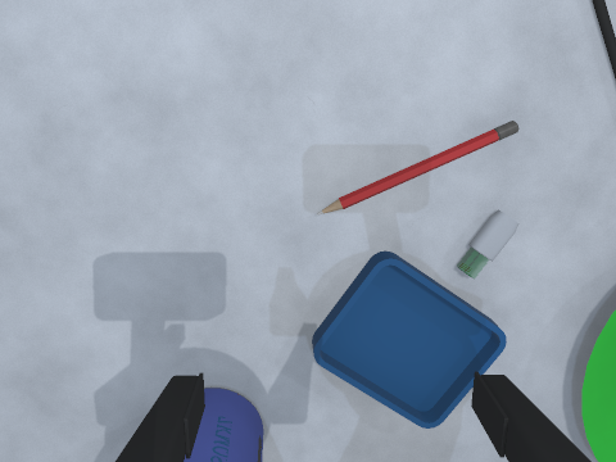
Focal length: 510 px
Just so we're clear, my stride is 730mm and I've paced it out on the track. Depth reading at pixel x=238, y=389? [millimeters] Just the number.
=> 336
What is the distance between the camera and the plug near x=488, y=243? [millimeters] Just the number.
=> 308
